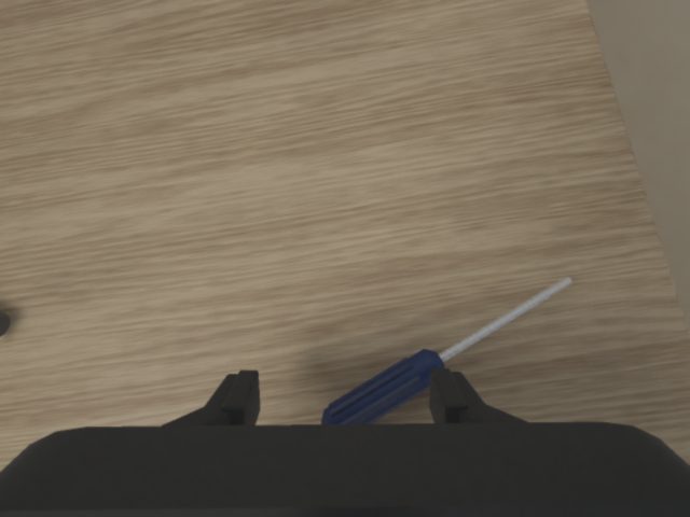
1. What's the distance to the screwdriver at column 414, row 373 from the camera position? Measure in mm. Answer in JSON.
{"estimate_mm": 155}
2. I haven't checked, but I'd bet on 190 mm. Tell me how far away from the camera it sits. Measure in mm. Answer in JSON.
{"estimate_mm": 155}
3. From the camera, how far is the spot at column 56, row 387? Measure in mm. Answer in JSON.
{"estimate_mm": 179}
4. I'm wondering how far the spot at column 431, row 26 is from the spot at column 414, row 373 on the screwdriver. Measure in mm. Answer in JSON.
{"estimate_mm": 149}
